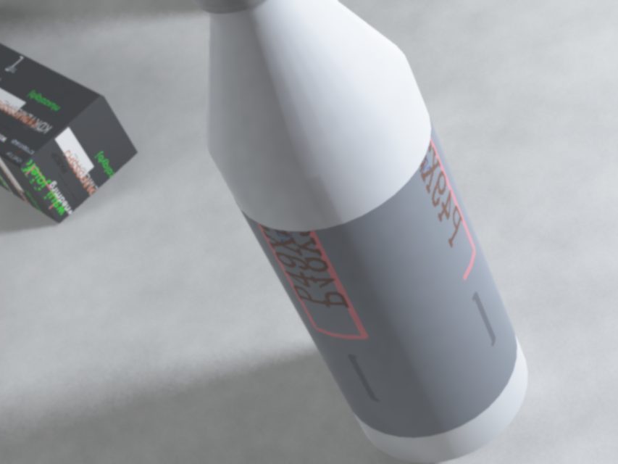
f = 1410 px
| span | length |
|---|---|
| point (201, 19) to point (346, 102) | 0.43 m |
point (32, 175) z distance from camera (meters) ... 0.772
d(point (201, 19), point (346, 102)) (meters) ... 0.43
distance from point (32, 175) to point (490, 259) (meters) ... 0.264
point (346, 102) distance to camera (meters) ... 0.473
